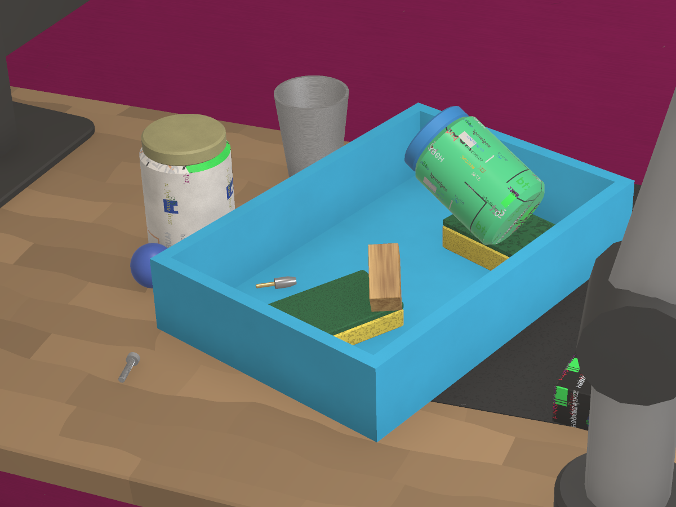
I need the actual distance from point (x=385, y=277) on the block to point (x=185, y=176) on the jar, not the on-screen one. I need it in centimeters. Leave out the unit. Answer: 21.4
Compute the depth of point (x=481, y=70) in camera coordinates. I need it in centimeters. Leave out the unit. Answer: 192.4
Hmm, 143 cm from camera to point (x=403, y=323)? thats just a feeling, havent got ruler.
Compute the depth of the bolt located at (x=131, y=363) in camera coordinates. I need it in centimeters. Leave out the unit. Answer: 143.2
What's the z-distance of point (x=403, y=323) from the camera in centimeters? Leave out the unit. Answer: 147.1
